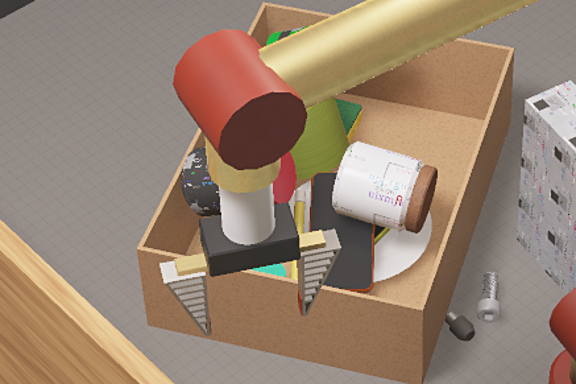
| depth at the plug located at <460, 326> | 1.92 meters |
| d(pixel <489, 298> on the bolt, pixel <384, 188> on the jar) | 0.16 meters |
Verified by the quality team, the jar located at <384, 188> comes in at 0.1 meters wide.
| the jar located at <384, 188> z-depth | 1.91 meters |
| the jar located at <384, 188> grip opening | 0.1 meters |
